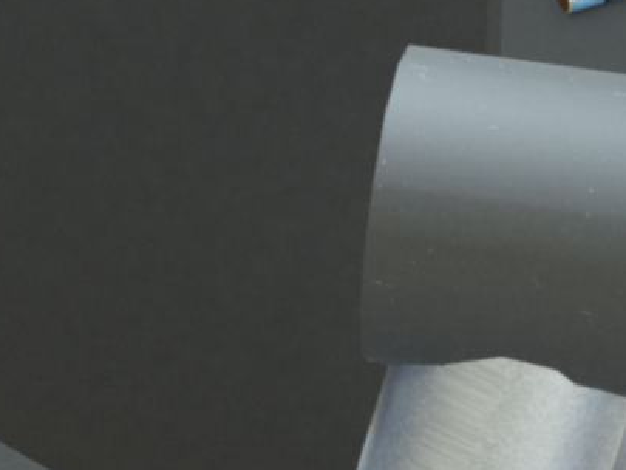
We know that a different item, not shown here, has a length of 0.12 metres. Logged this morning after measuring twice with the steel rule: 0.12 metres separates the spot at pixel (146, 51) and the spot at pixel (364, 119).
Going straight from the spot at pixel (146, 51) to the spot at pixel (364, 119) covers 0.12 metres.
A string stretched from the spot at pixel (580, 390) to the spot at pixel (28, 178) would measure 0.53 metres.
